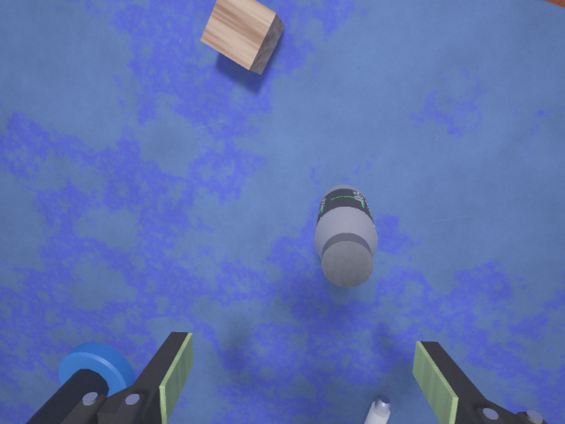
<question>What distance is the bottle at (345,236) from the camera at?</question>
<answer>~19.2 cm</answer>
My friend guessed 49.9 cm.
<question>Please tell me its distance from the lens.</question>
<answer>~19.2 cm</answer>
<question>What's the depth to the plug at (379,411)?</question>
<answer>~34 cm</answer>
